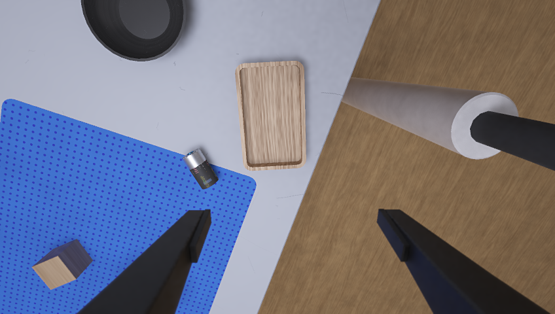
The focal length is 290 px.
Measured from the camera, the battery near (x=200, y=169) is 38 cm away.
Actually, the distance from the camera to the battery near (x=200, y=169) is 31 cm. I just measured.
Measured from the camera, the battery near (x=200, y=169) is 31 cm away.
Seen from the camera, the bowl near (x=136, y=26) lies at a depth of 28 cm.
